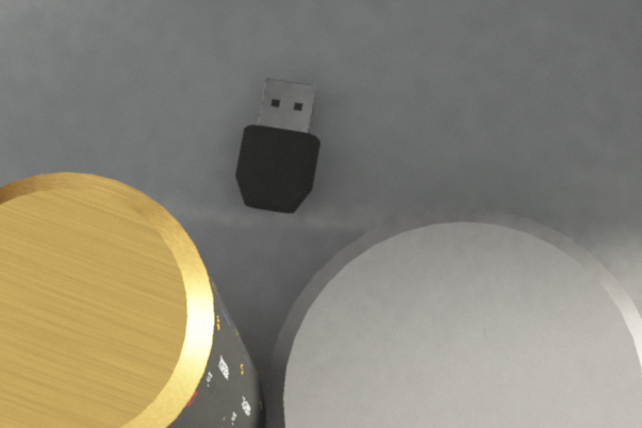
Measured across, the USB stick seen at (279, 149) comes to 0.02 m.
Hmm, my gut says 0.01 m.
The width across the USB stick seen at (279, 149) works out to 0.02 m.
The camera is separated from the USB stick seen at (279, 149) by 0.55 m.
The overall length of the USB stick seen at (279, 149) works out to 0.03 m.
